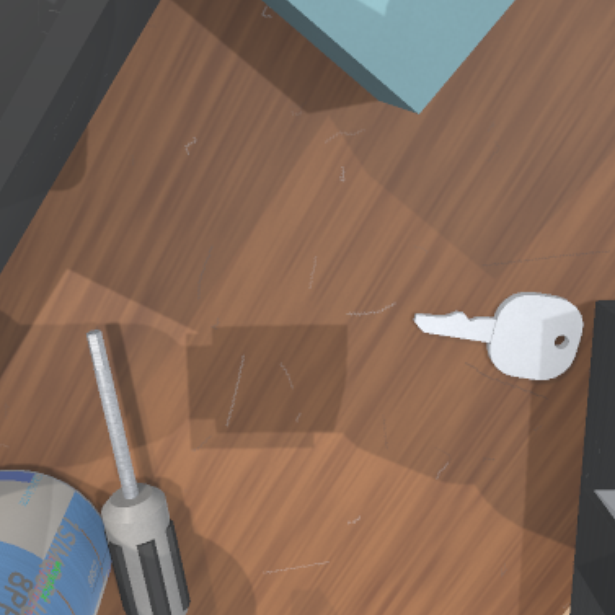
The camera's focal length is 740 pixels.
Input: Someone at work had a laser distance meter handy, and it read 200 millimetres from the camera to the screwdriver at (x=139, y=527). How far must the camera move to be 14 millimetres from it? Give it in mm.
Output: 186
